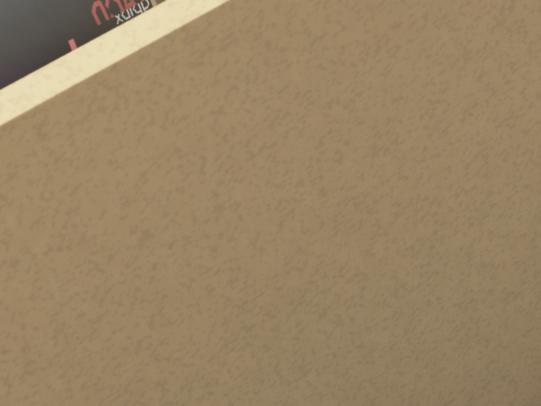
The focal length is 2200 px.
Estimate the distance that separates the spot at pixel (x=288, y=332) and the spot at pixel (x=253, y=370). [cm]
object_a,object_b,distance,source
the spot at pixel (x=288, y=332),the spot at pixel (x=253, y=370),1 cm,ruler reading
1 centimeter

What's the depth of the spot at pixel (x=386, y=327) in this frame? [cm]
Roughly 45.3 centimeters

